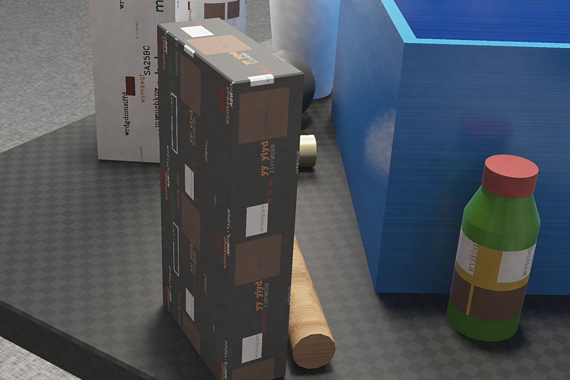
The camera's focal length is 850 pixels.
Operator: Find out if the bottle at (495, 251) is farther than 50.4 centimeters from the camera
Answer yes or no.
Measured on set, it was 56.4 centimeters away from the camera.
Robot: yes
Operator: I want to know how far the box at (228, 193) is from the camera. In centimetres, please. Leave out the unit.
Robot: 47.1
